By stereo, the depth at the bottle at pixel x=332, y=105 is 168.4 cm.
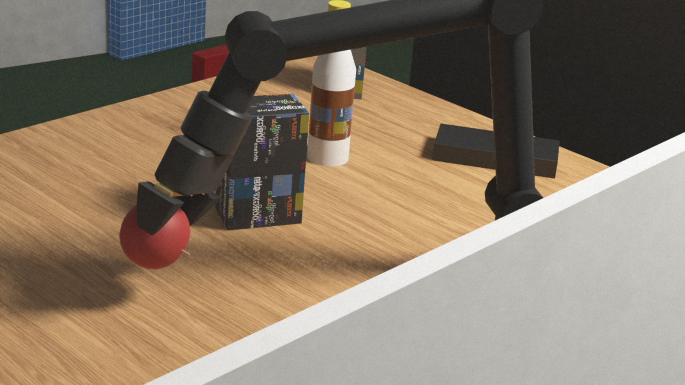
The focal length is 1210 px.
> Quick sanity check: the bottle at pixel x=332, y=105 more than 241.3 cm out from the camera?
Nope.
